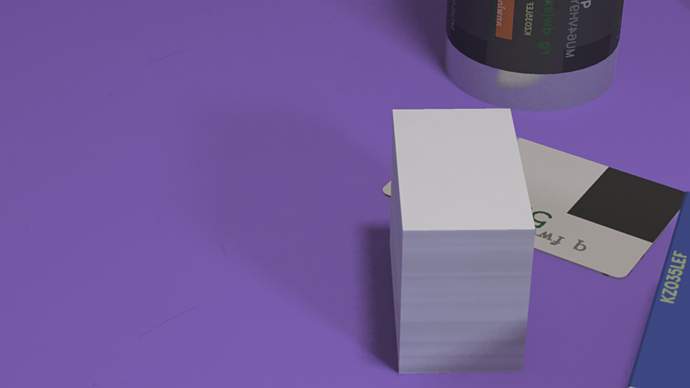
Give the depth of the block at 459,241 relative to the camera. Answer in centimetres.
38.8
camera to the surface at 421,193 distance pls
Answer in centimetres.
39.9
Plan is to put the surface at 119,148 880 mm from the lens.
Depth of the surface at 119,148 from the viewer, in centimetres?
50.8
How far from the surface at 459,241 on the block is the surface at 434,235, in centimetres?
0.7
